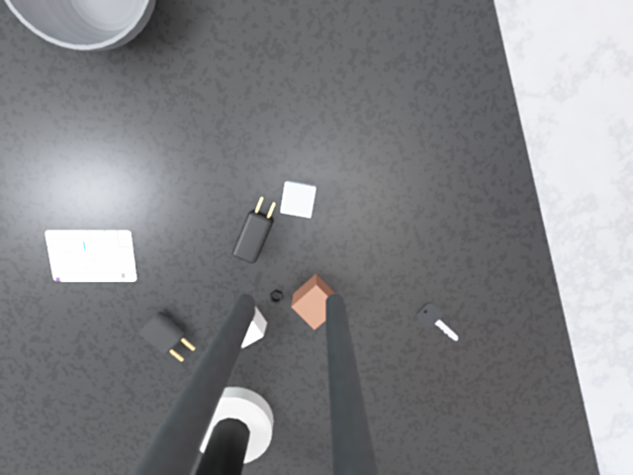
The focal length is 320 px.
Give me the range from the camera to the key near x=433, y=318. around 35 cm
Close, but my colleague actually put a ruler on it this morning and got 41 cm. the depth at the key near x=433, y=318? 41 cm
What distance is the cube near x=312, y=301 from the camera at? around 36.5 cm
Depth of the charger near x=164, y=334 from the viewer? around 39.4 cm
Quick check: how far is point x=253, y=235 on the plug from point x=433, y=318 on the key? around 25.1 cm
